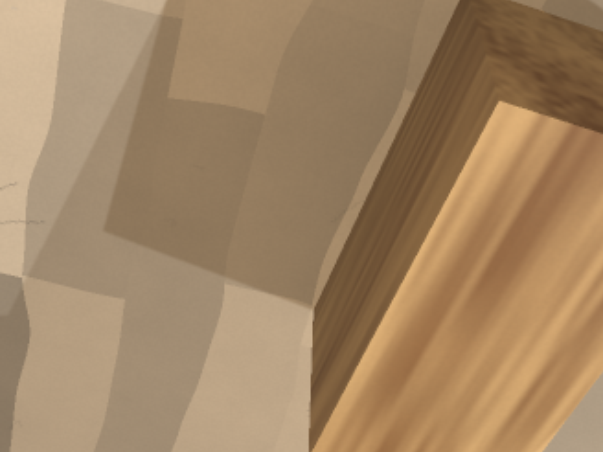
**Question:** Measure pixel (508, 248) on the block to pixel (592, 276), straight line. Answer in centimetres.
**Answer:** Roughly 1.5 cm

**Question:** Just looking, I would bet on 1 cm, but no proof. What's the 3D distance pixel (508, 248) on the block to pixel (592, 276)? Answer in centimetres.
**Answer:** Roughly 1.5 cm

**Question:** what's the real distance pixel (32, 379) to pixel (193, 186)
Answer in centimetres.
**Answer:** Roughly 7.5 cm

